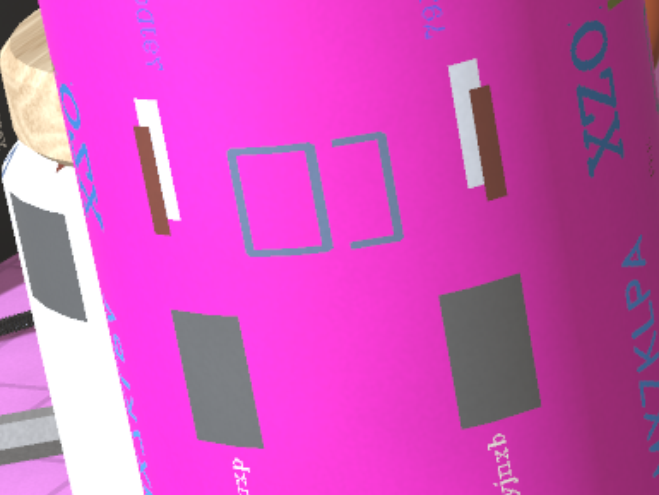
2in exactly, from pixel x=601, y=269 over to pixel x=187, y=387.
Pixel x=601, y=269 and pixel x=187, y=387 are 2in apart.
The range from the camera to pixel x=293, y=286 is 13in.
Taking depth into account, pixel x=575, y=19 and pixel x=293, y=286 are 2in apart.
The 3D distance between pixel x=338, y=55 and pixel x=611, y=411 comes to 2in.
